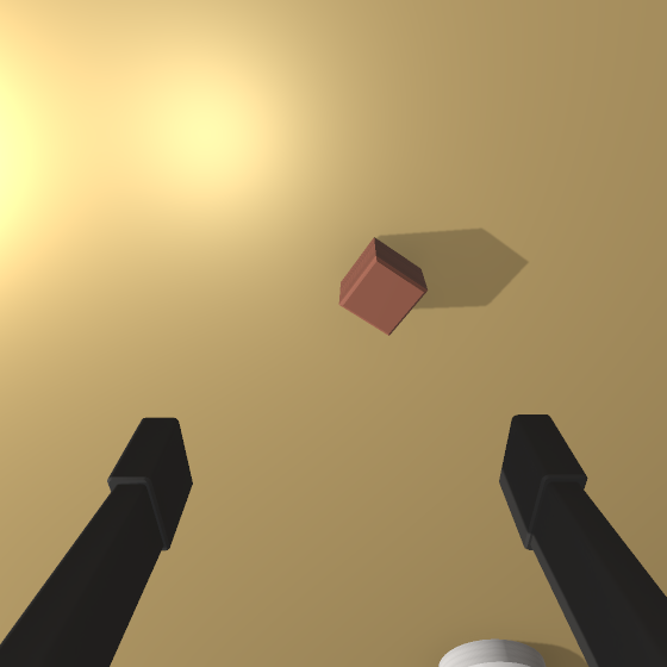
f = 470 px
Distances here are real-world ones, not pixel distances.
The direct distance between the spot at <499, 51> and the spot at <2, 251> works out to 24.8 cm.
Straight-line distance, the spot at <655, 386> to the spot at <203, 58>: 27.9 cm.
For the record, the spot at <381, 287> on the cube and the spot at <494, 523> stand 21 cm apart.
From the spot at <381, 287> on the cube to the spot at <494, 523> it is 21 cm.
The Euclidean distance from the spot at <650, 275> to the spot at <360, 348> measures 14.9 cm.
